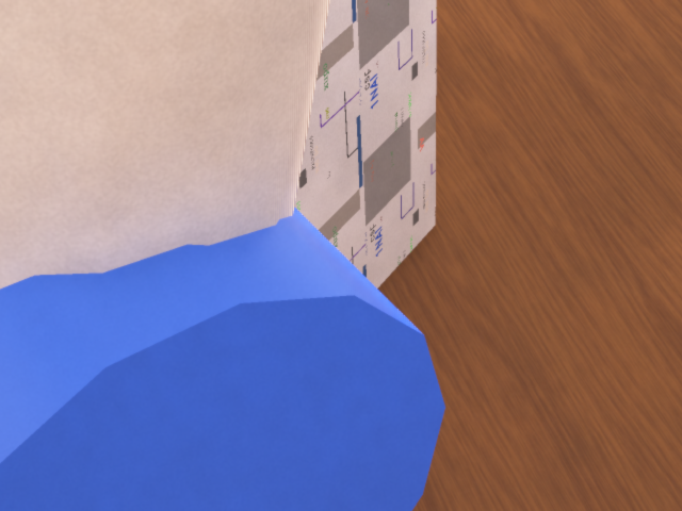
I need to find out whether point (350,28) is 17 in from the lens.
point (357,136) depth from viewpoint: 19 in
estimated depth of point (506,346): 21 in
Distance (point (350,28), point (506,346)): 5 in
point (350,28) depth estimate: 18 in
